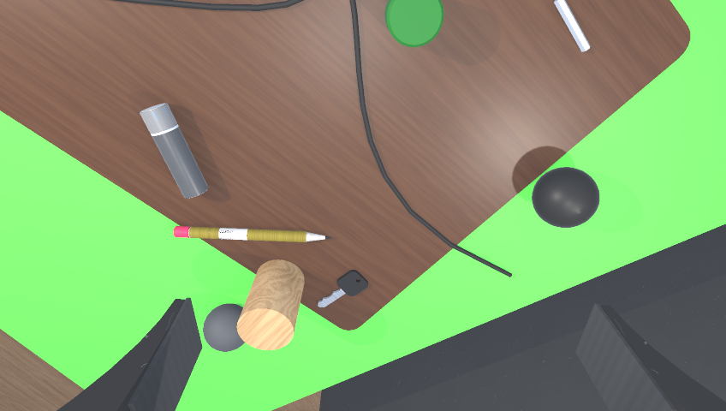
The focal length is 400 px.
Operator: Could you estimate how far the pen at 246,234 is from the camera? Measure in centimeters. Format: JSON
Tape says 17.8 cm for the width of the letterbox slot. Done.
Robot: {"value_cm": 31.5}
